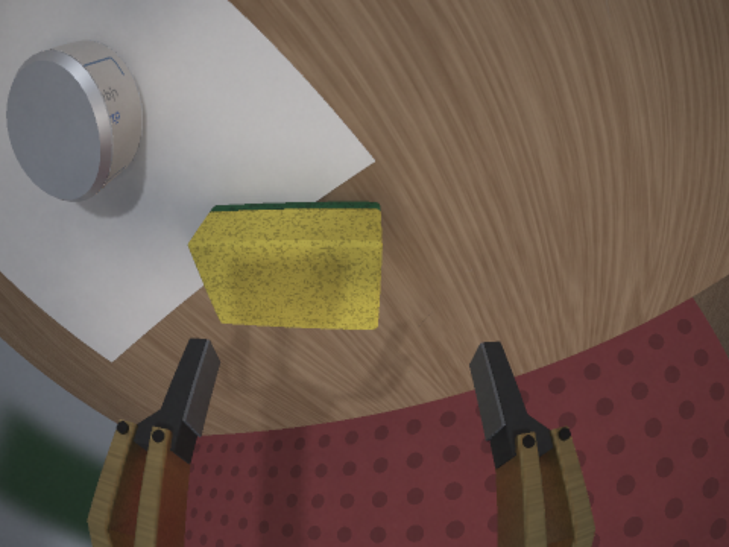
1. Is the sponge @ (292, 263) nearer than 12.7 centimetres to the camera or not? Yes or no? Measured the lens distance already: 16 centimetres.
no
